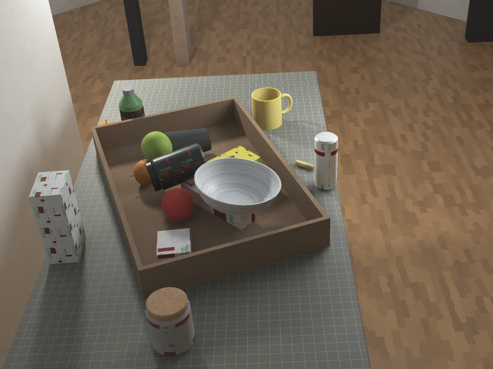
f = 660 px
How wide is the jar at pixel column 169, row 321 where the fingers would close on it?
76 mm

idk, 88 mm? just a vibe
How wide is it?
76 mm

